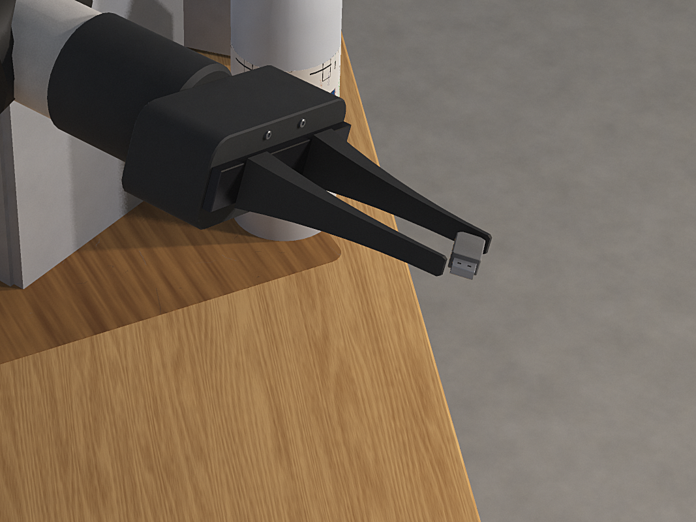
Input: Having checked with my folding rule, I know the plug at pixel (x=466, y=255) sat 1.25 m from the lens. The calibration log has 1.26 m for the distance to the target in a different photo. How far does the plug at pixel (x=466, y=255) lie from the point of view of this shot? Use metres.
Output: 1.25 m
